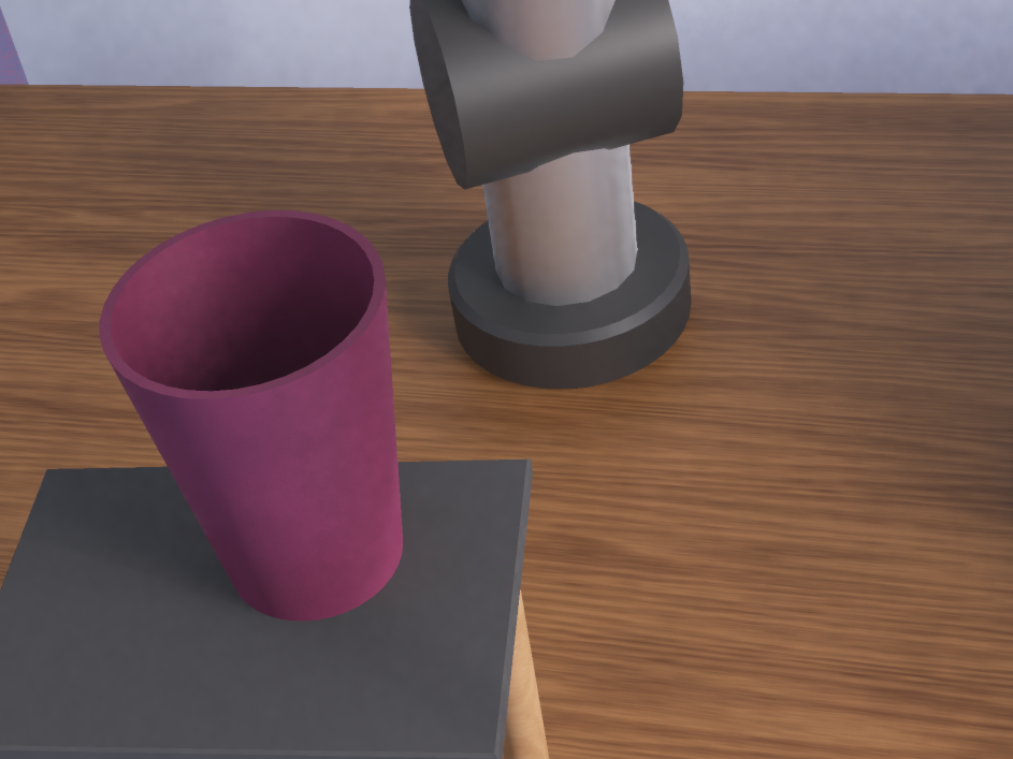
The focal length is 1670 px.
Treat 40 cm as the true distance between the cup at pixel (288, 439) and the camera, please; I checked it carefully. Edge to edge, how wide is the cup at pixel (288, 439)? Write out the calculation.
Depth ≈ 40.0 cm, as given
Edge pixels: (172, 473), (390, 352)
Span in the image = sqrt((390 - 172)^2 + (473 - 352)^2) = 249 px
Real span = depth * span in the image / focal length = 40.0 * 249 / 1670 = 6.0 cm
